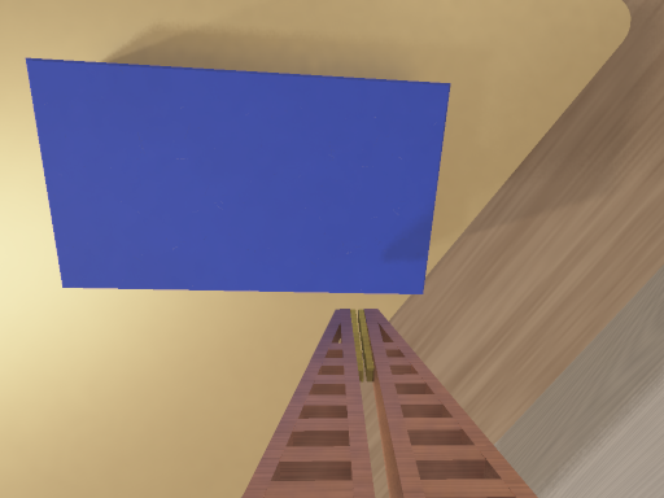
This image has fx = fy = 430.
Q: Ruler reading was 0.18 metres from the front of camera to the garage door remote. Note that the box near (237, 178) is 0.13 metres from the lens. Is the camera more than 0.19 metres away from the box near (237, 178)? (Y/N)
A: N
